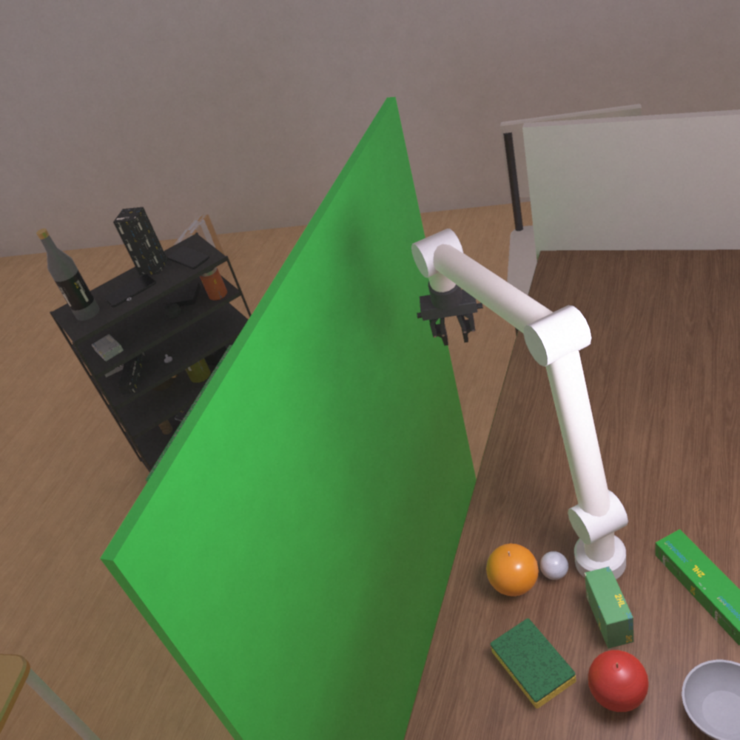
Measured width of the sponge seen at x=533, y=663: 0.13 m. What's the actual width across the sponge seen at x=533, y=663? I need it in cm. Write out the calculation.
Physical size = 13.0 cm (from the question)
So the width is 13.0 cm.
